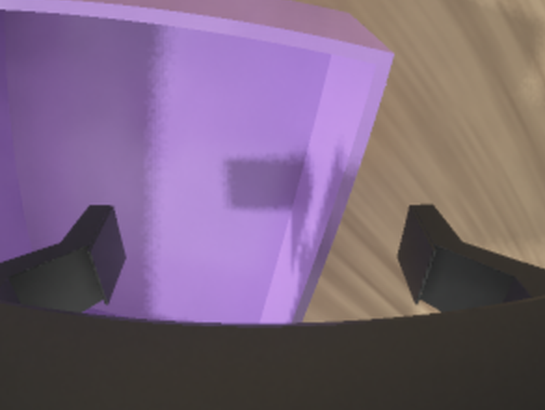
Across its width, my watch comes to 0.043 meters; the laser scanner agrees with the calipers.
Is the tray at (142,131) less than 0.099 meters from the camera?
no
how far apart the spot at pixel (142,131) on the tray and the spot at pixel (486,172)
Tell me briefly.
0.118 meters or so.
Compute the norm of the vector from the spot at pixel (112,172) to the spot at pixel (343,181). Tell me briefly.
Approximately 0.085 meters.
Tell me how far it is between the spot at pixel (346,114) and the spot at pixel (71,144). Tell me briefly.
Roughly 0.093 meters.
